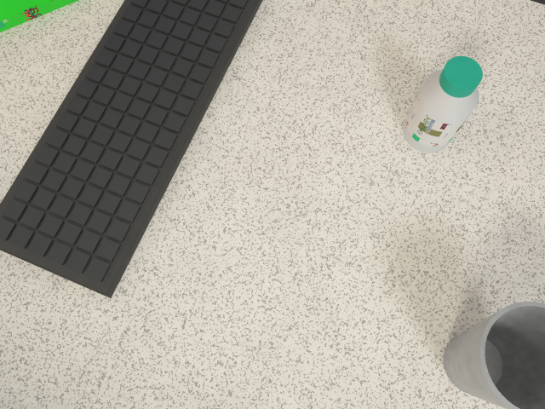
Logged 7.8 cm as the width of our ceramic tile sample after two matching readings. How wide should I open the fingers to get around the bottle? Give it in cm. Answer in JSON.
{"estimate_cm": 4.5}
